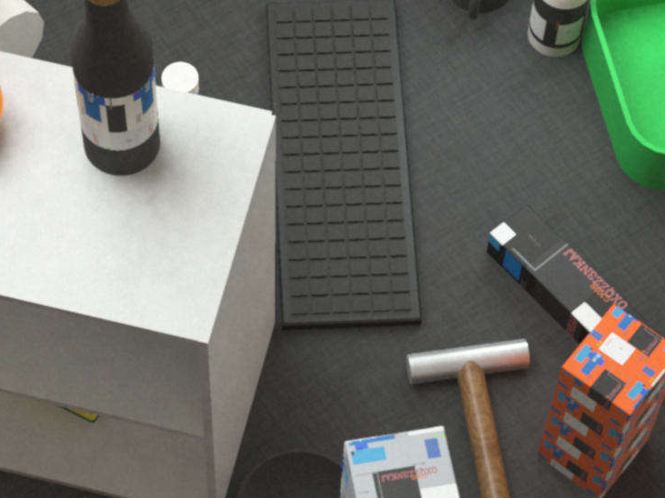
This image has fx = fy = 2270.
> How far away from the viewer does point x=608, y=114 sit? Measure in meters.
2.21 metres
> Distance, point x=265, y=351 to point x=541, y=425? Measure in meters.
0.26 metres
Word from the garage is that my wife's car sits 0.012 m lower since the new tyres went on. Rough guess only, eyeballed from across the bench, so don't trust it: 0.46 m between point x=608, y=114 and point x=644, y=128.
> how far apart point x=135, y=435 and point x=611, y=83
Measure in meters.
0.57 metres
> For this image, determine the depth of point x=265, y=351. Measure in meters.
2.09 metres
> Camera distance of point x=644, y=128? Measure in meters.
2.22 metres
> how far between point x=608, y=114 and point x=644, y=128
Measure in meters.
0.04 metres
